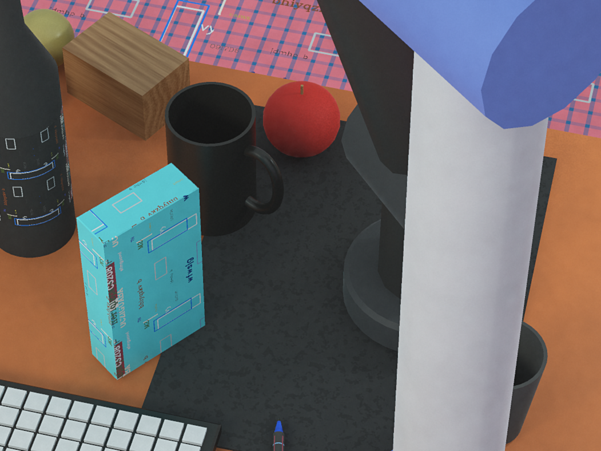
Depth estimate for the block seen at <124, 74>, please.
1.75 meters
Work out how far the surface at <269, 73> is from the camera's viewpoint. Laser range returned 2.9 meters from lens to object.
2.9 meters
